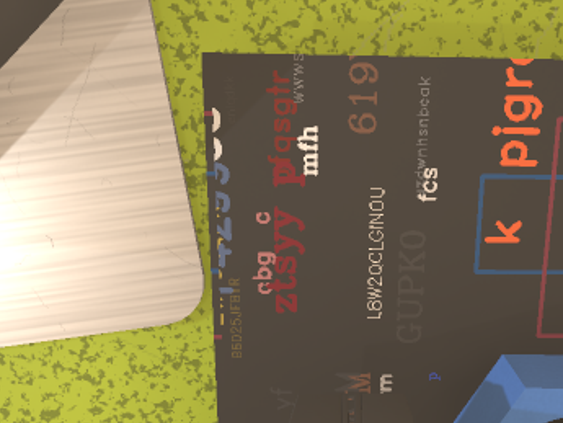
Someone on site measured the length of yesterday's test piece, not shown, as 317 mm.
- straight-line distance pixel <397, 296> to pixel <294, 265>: 22 mm
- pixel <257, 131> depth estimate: 130 mm
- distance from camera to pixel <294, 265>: 134 mm
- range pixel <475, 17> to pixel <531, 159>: 40 mm
